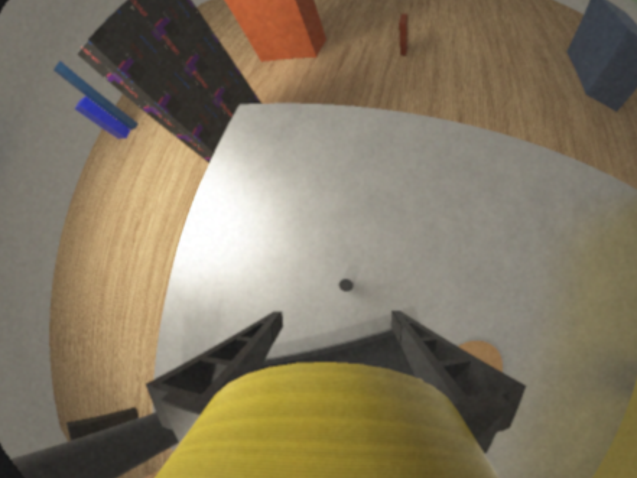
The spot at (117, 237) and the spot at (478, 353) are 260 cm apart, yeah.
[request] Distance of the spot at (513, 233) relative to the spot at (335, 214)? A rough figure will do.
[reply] 28 cm
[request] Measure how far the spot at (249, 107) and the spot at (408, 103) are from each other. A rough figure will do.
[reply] 119 cm
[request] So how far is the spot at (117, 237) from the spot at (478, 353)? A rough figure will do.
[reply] 260 cm
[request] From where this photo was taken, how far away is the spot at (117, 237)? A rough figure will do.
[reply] 181 cm
